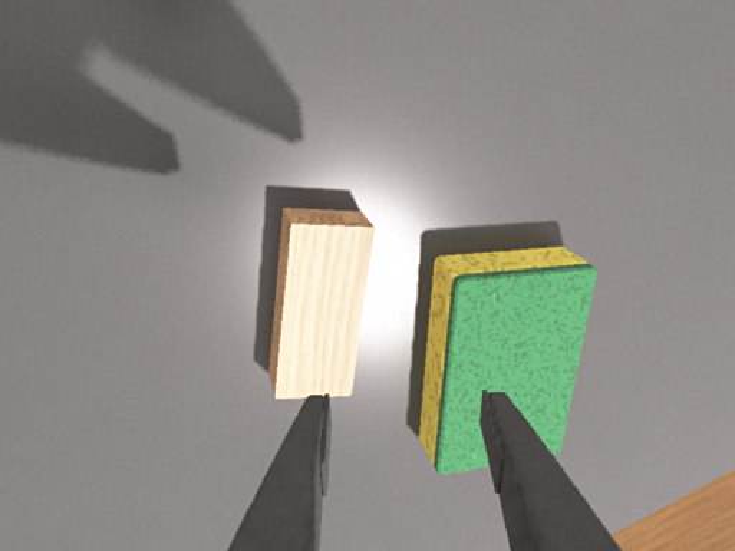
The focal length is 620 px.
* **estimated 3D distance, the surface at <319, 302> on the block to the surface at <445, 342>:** 62 millimeters
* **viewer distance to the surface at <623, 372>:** 339 millimeters
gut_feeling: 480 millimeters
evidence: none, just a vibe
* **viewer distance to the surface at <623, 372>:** 339 millimeters
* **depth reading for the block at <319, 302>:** 247 millimeters
